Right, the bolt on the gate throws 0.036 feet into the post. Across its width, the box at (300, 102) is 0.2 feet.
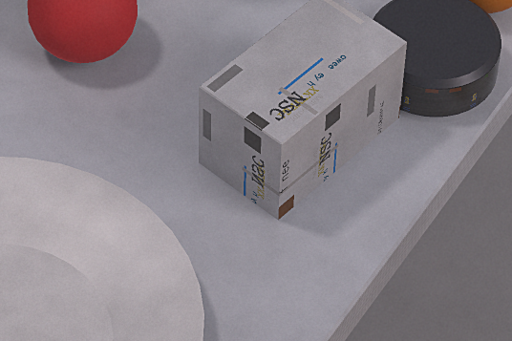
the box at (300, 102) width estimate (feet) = 0.2
